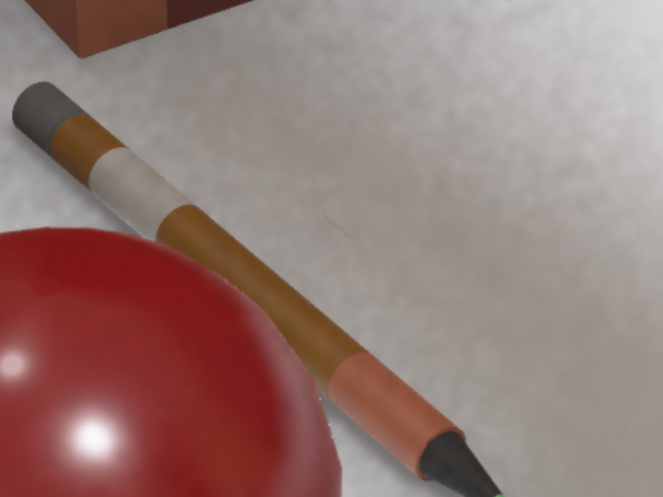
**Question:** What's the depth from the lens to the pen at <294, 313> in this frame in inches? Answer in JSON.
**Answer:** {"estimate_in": 17.8}

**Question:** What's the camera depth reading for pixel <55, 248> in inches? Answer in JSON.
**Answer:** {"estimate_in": 15.1}

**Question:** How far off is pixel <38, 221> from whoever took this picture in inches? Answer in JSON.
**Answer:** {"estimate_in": 18.8}

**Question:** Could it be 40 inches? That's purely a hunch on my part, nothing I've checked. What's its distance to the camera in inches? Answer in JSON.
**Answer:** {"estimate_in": 18.8}

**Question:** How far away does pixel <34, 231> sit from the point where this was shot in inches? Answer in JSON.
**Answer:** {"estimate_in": 15.3}

